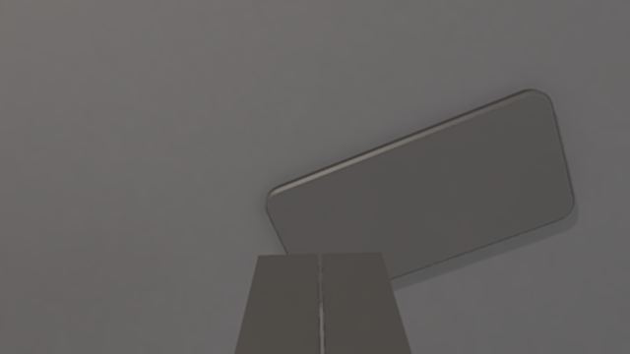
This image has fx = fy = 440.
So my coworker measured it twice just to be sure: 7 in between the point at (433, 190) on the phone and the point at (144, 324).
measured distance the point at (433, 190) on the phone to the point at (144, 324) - 7 in
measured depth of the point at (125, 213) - 8.9 in
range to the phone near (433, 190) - 8.5 in
